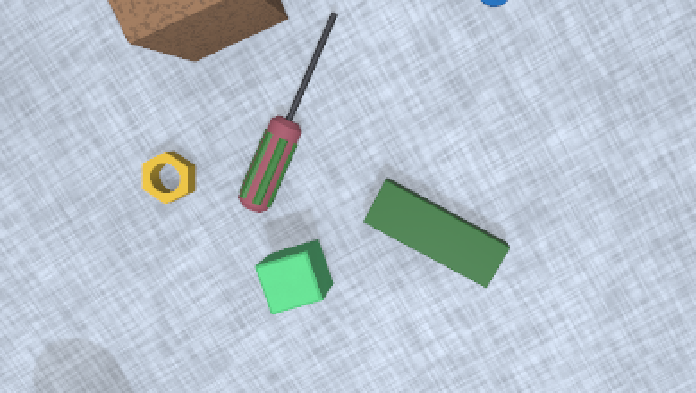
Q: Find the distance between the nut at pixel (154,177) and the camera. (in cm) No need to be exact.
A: 39 cm
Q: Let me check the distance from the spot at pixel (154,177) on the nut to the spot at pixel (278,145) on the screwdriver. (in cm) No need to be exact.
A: 8 cm
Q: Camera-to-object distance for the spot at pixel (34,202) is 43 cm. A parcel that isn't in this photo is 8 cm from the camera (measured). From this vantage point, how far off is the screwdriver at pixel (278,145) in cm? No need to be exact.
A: 39 cm
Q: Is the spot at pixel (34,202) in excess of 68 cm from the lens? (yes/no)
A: no
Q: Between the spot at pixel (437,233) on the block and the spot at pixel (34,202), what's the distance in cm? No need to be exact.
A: 25 cm
